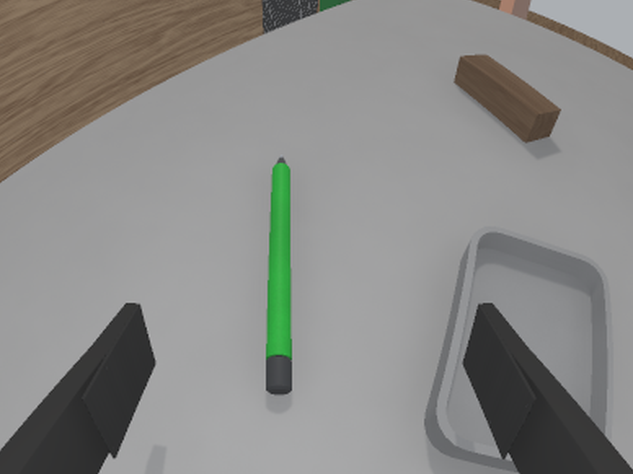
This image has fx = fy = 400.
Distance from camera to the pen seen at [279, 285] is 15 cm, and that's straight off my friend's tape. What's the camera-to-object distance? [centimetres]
15 centimeters
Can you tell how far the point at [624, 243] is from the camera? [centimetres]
18 centimeters
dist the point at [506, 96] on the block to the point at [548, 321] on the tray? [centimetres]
15.6 centimeters
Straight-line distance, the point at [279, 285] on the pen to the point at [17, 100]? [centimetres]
49.6 centimeters
